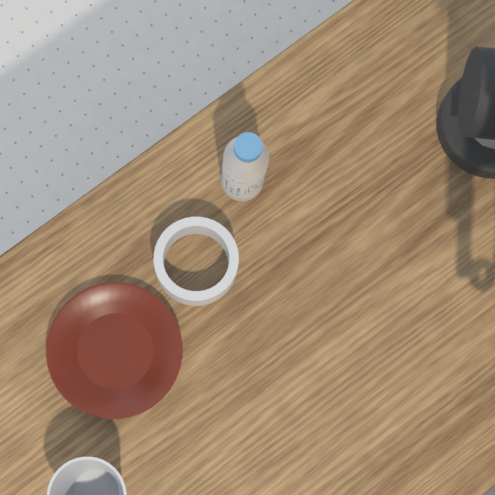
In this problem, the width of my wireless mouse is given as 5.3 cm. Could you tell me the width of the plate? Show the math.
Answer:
Depth: about 119.0 cm
Edge pixels: (46, 350), (182, 350)
Apparent size = 182 - 46 = 136 px
Focal length: about 1030 px
True size = depth * apparent size / focal length = 119.0 * 136 / 1030 = 15.7 cm
